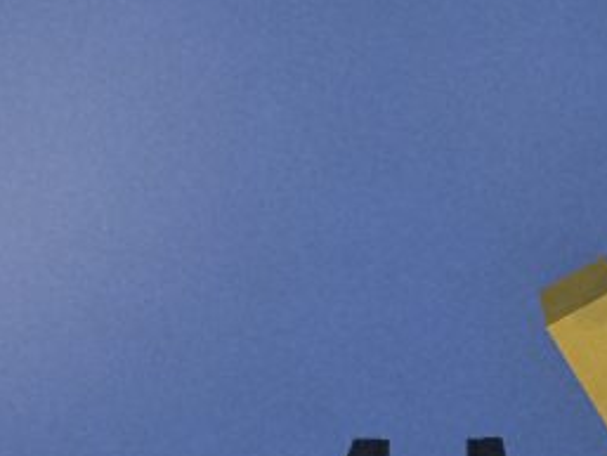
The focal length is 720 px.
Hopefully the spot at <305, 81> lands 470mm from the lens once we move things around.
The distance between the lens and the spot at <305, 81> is 274mm.
